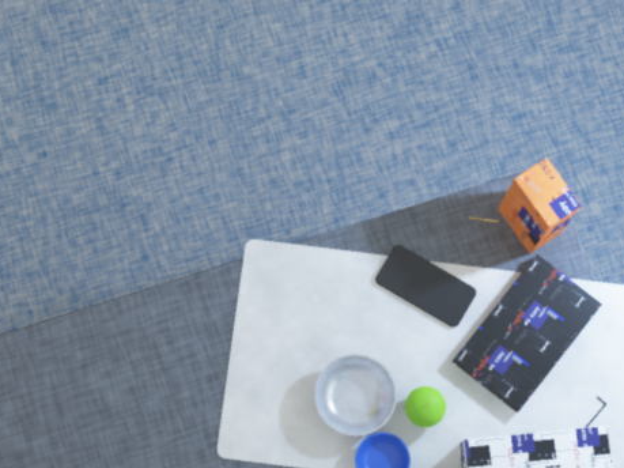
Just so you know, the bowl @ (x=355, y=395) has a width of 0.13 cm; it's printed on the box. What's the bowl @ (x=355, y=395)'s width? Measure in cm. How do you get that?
0.13 cm can't be right, so I'll go by the picture.
Distance ≈ 205.5 cm
Edge pixels: (326, 423), (384, 366)
Apparent span = √((384 - 326)² + (423 - 366)²) = 81 px
Focal length ≈ 1310 px
Real span = distance · apparent span / focal length = 205.5 · 81 / 1310 = 12.7 cm
